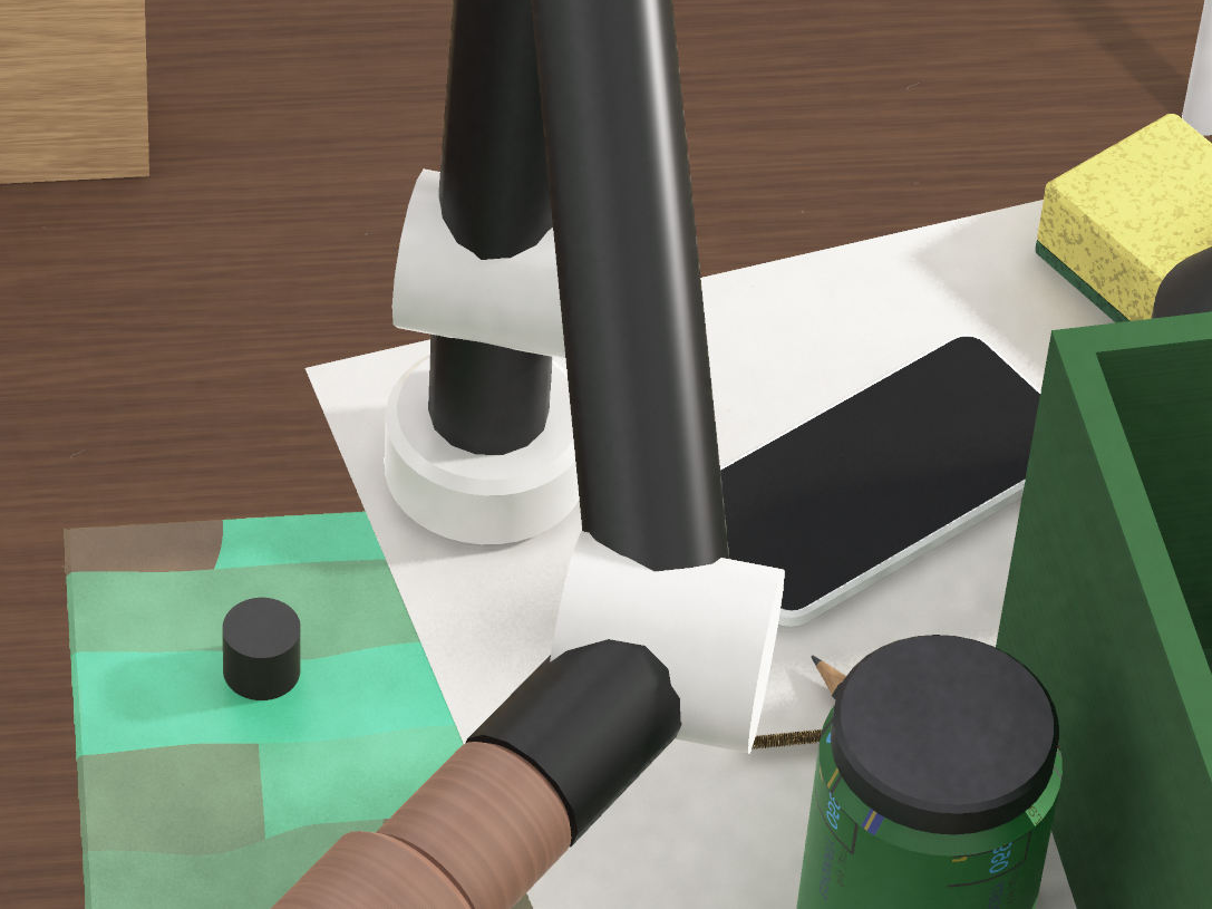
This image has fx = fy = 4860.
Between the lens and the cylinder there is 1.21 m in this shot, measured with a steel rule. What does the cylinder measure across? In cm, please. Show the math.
Depth ≈ 121.0 cm (given)
Edges: (223, 649), (300, 649)
Size in the image = 300 - 223 = 77 px
Real size = depth × size in the image / focal length = 121.0 × 77 / 4860 = 1.9 cm
